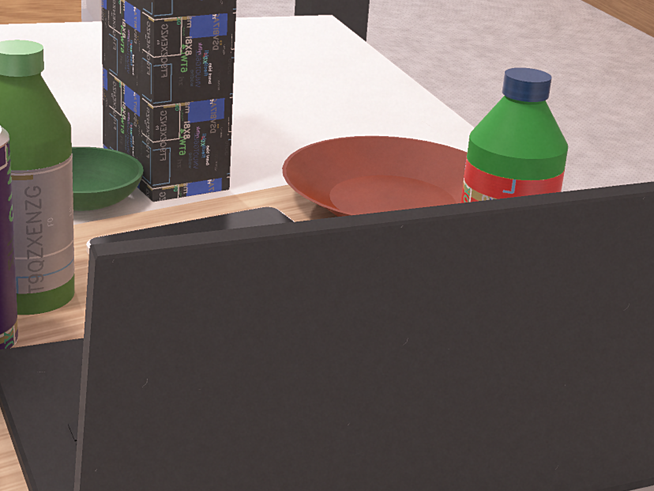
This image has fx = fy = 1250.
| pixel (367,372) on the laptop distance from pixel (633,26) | 479 cm. |
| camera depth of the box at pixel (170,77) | 90 cm. |
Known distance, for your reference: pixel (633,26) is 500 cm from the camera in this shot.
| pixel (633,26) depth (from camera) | 500 cm. |
